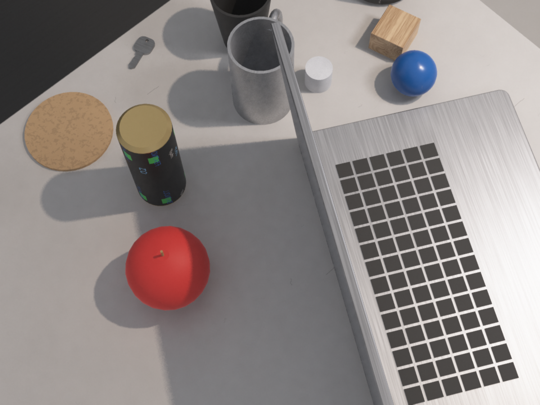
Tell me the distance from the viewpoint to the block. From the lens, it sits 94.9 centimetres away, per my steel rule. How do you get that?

Depth ≈ 94.9 cm (from the question)
There's nothing to calculate: the depth is 94.9 cm.
